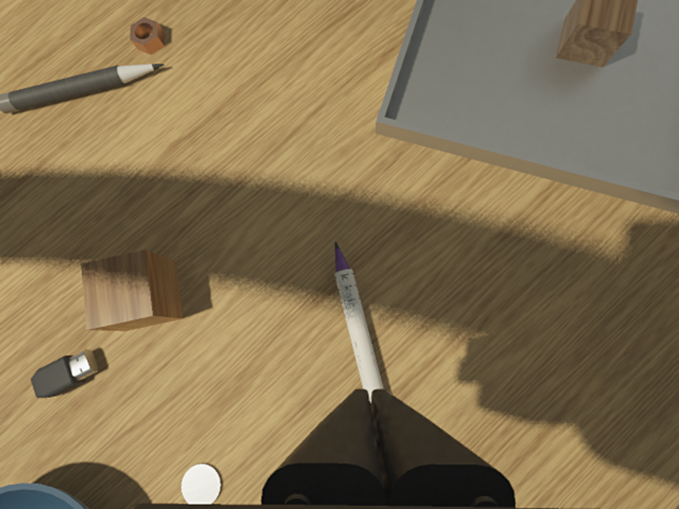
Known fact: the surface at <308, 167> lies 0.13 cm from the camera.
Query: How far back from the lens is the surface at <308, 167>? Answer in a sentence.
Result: Roughly 26.3 cm. The 0.13 cm figure must have the wrong number or unit.
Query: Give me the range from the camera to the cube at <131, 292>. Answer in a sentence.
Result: It's roughly 21.8 cm from the lens.
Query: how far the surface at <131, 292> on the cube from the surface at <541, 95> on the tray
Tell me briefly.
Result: Just about 26.6 cm.
